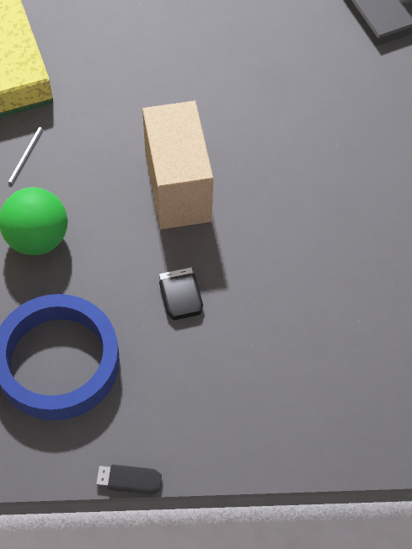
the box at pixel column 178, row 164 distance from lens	78.9 cm
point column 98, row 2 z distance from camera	96.3 cm
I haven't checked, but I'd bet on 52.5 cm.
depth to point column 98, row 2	96.3 cm
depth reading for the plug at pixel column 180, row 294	79.7 cm
